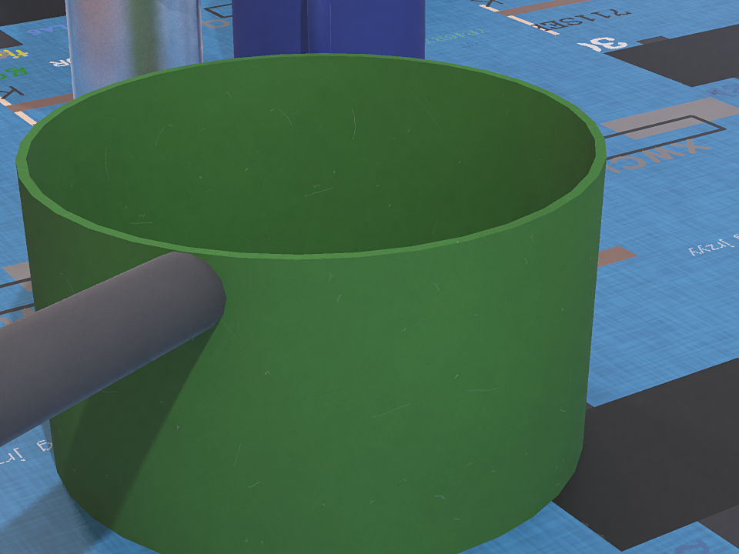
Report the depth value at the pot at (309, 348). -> 0.429m
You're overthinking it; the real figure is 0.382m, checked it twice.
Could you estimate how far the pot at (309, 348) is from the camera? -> 0.382m
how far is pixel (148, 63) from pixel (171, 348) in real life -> 0.236m
